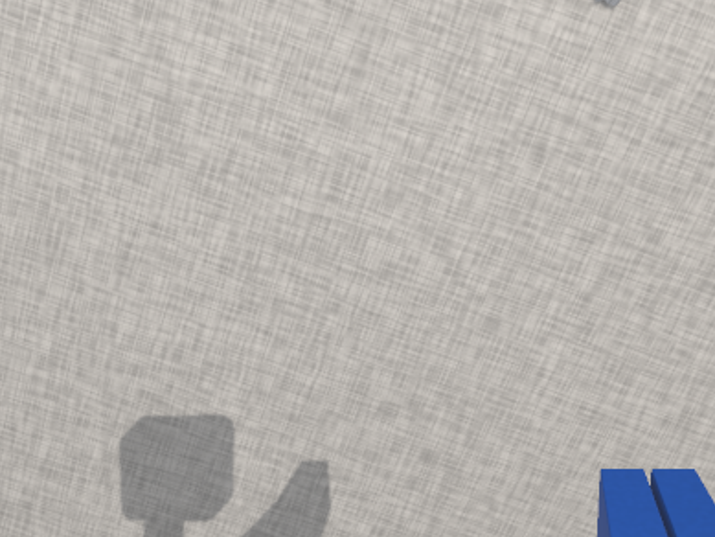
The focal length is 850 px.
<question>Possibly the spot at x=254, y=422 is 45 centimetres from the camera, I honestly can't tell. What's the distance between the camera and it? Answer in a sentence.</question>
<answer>The camera sees the spot at x=254, y=422 at a depth of 36.9 centimetres.</answer>
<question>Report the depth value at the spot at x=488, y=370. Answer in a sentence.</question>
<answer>Seen from the camera, the spot at x=488, y=370 lies at a depth of 34.8 centimetres.</answer>
